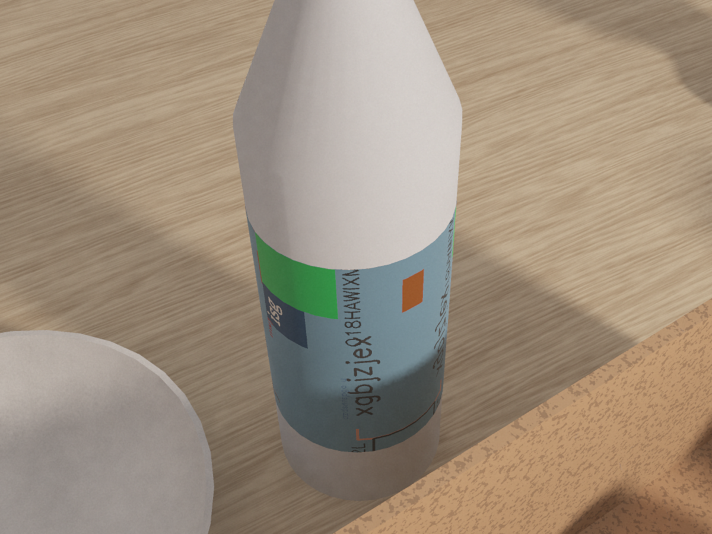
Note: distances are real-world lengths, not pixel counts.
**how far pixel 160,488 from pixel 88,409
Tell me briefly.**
It's about 5.8cm.

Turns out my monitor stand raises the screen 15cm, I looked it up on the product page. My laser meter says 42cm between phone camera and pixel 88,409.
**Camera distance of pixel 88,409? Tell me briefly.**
42cm from the camera.

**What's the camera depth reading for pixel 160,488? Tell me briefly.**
39.1cm from the camera.

